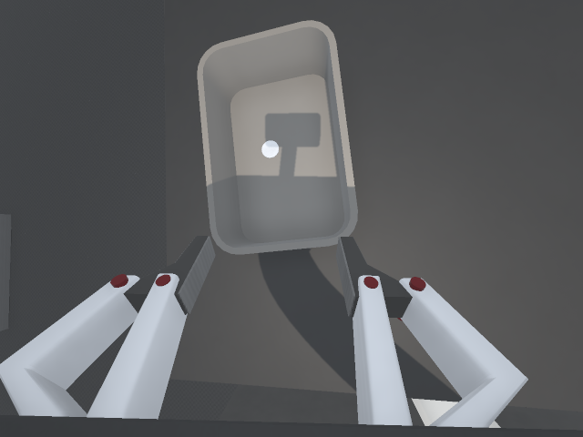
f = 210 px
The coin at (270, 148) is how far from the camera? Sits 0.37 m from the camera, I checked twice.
It's 0.37 m away.
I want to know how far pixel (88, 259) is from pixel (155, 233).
Straight line: 0.631 m.
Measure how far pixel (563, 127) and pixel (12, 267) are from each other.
It comes to 3.218 m.
